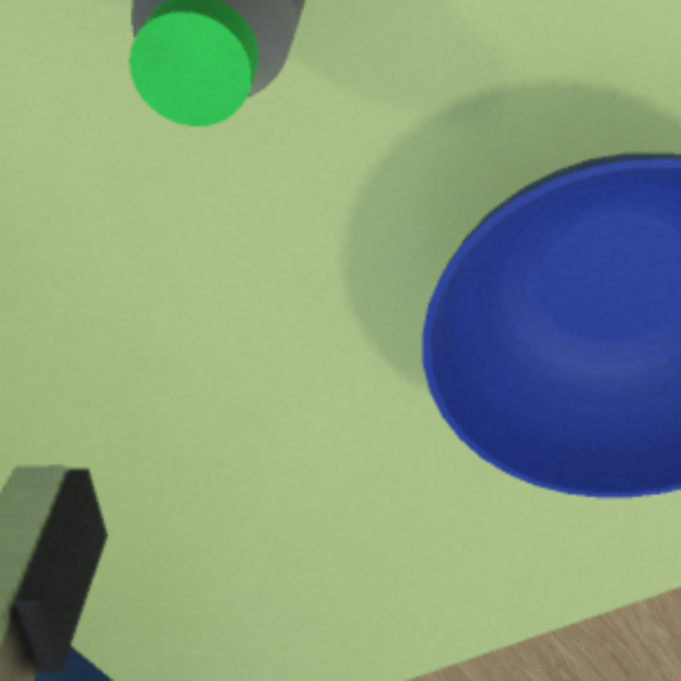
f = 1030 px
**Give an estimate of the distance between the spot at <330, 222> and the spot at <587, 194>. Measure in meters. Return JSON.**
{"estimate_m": 0.096}

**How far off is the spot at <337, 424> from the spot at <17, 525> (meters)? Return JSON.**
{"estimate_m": 0.357}

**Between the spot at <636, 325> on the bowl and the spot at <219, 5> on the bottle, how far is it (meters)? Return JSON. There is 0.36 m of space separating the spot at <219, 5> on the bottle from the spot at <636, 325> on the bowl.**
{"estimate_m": 0.36}

